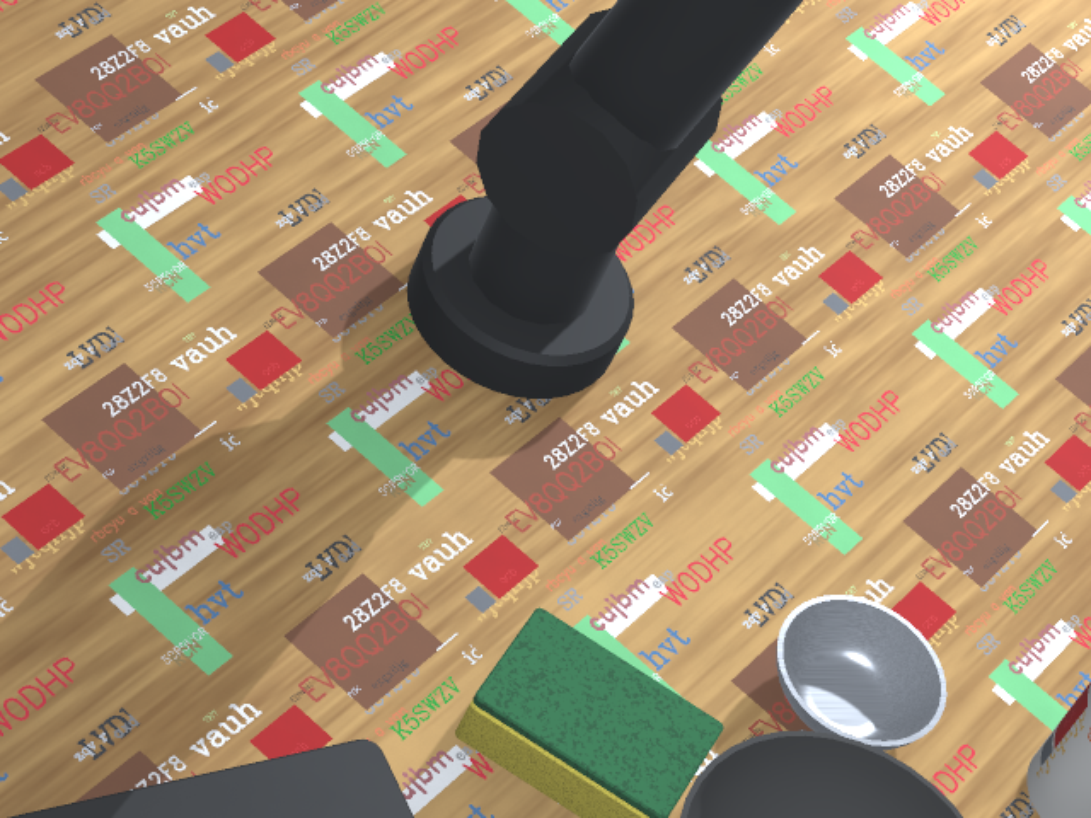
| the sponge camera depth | 1.61 m. |
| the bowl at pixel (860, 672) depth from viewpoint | 1.73 m. |
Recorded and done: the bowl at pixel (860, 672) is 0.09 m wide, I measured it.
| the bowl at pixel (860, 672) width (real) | 0.09 m. |
